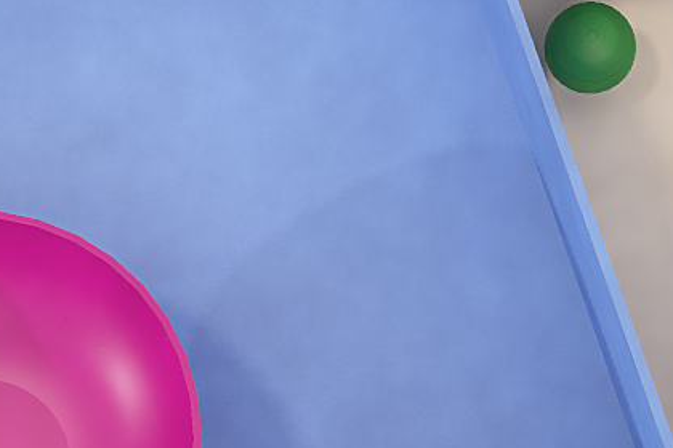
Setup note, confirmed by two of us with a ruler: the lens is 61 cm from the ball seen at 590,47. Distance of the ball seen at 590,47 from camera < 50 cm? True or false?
False.

